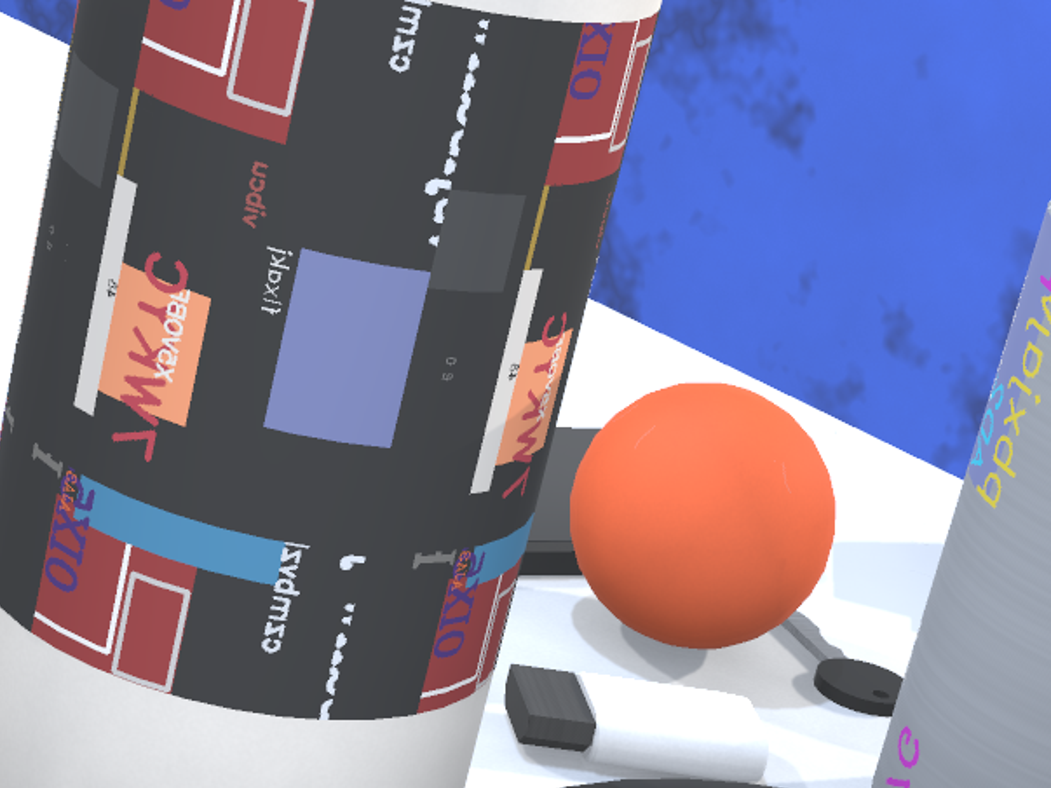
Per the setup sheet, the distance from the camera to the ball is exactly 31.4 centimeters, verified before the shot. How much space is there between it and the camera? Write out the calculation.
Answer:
Depth ≈ 31.4 cm (as stated)
There's nothing to calculate: the depth is 31.4 cm.
